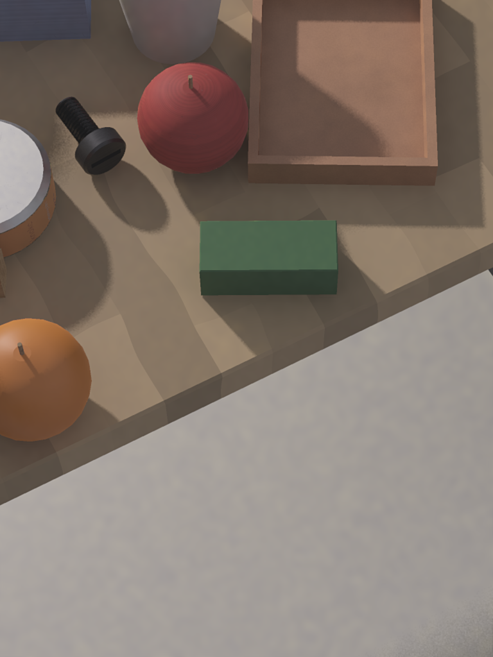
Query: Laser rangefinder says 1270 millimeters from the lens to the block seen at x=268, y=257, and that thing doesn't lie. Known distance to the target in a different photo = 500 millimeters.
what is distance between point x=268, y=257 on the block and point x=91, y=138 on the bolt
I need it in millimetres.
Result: About 179 millimeters
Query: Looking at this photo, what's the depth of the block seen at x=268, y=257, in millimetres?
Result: 1270 millimeters
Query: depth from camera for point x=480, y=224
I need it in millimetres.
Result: About 1327 millimeters
